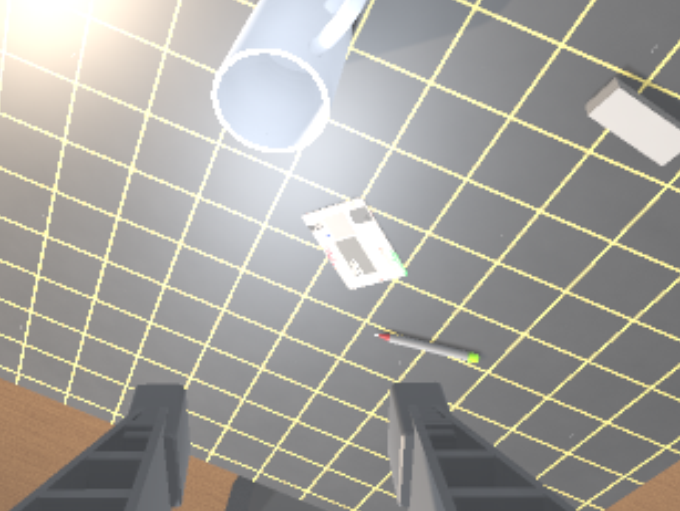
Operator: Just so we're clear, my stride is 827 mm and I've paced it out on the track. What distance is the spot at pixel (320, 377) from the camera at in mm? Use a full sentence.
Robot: In camera coordinates, the spot at pixel (320, 377) has a depth of 709 mm.
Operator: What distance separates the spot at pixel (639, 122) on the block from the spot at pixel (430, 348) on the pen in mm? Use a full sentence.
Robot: Between the spot at pixel (639, 122) on the block and the spot at pixel (430, 348) on the pen, the distance is 265 mm.
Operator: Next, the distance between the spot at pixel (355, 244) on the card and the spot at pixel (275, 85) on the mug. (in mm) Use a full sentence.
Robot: The 3D distance between the spot at pixel (355, 244) on the card and the spot at pixel (275, 85) on the mug comes to 168 mm.
